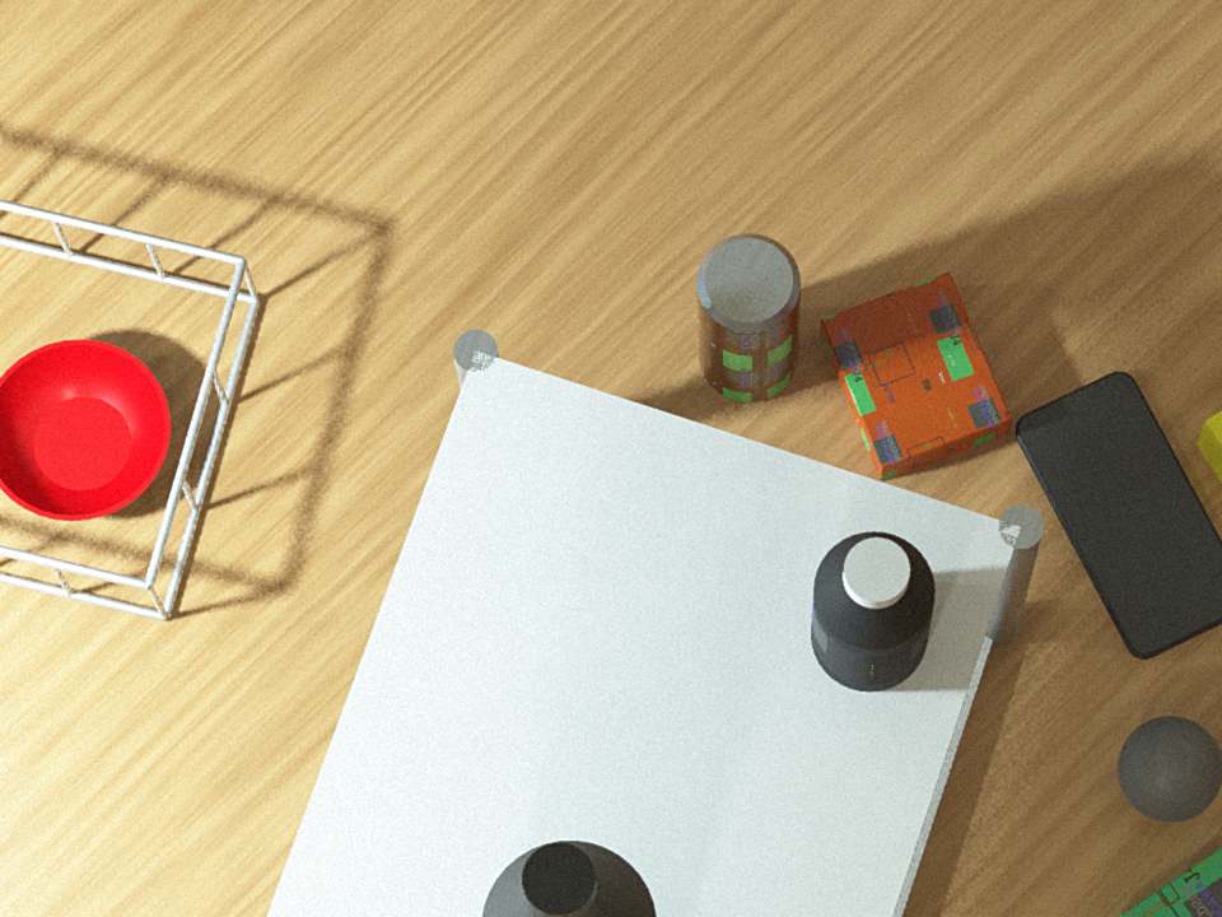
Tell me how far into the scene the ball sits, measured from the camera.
roughly 7.6 feet
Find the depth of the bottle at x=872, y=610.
roughly 6.8 feet
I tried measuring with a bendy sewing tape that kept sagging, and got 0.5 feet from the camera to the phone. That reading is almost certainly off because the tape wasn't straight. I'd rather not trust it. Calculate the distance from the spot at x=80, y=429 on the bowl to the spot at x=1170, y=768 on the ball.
roughly 2 feet
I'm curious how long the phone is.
roughly 0.5 feet
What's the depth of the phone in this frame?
roughly 7.8 feet
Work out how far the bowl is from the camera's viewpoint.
roughly 7.9 feet
